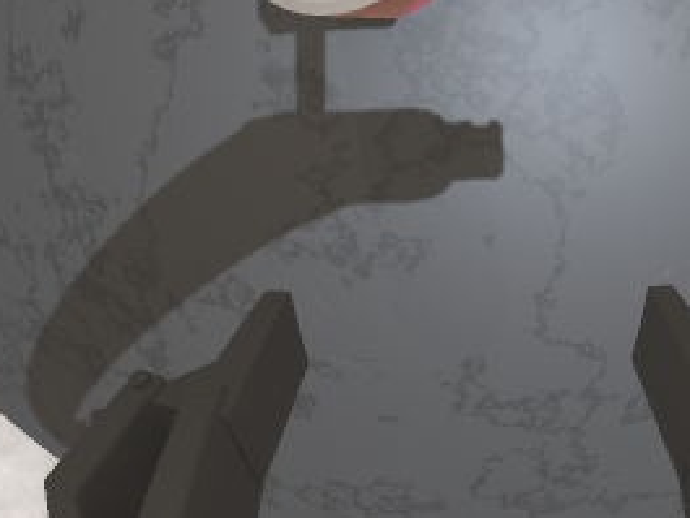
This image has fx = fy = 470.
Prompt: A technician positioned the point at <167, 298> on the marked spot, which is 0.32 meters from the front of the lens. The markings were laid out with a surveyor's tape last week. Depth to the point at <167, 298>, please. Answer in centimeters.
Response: 32 cm

